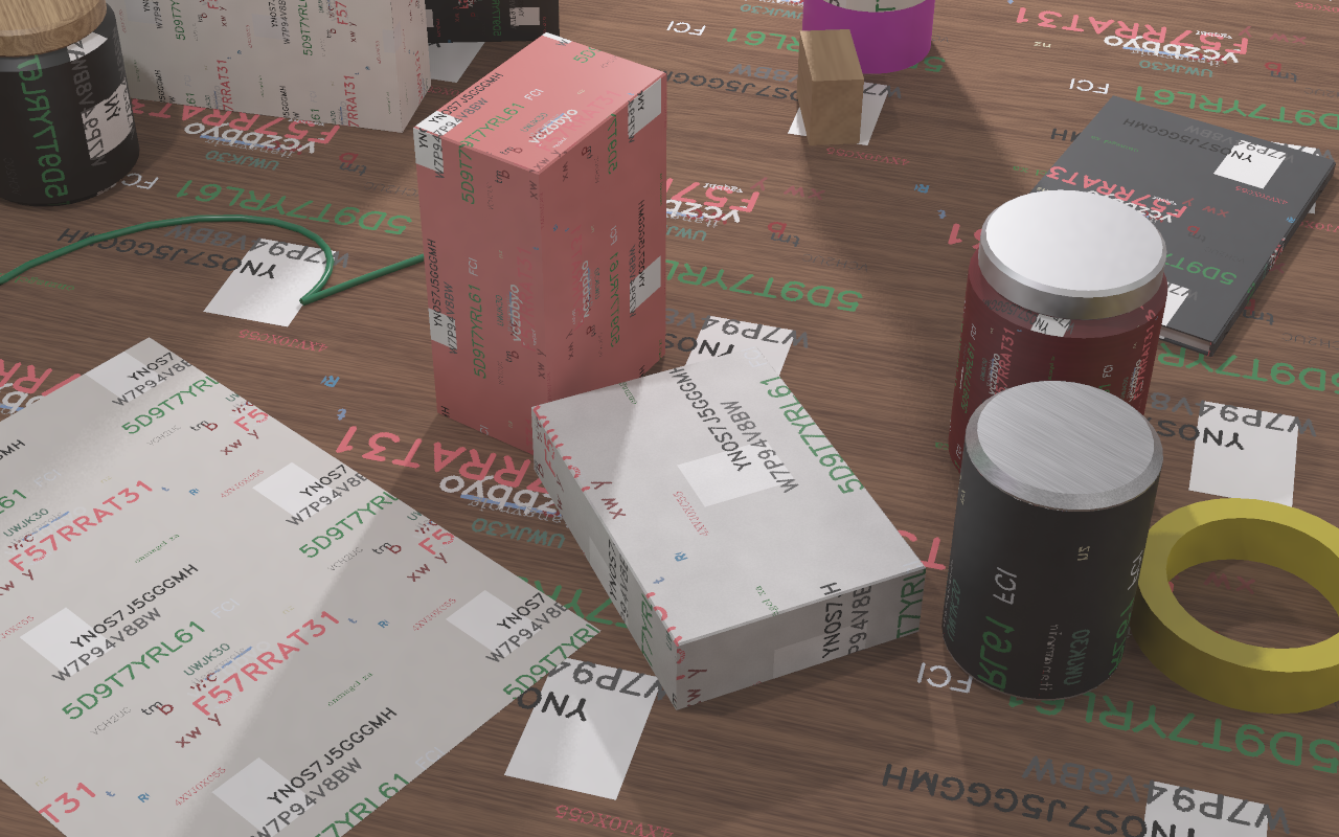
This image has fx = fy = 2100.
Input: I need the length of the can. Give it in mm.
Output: close to 126 millimetres
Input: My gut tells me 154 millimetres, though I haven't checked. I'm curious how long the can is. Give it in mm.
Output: That's around 126 millimetres.
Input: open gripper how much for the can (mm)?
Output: It measures about 72 millimetres.
